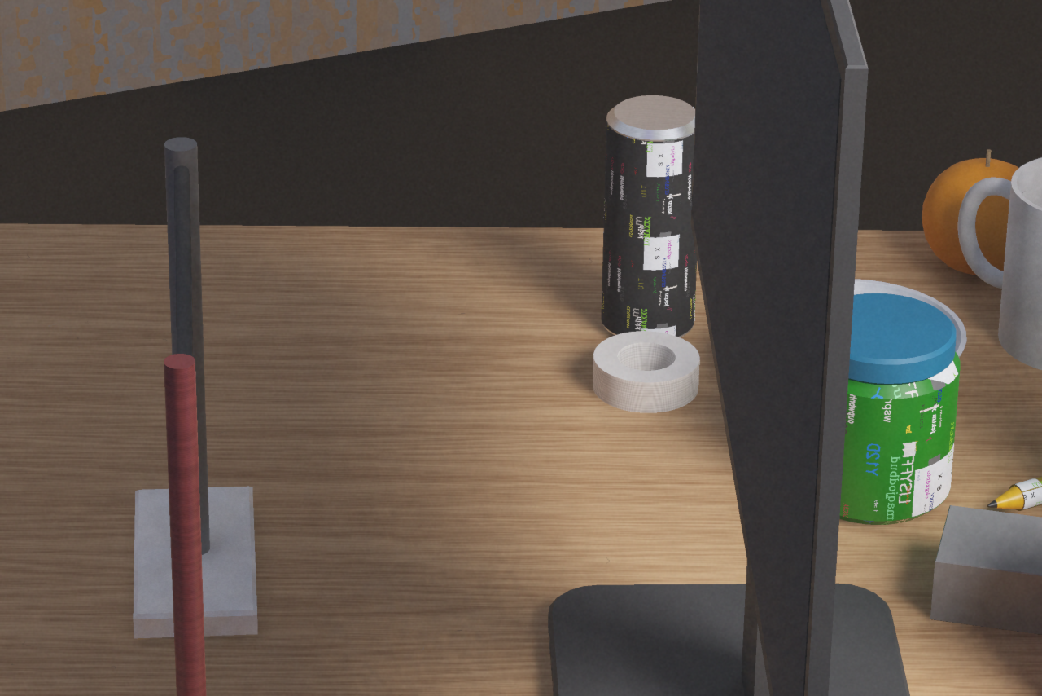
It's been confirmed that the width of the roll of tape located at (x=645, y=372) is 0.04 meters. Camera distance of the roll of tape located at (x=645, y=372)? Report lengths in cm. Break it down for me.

Actual span ≈ 4.0 cm (from the question)
Opposite edges: (594, 370), (699, 373)
Apparent span = sqrt((699 - 594)^2 + (373 - 370)^2) = 105 px
Focal length ≈ 3700 px
Depth = focal length * actual span / apparent span = 3700 * 4.0 / 105 = 141.0 cm
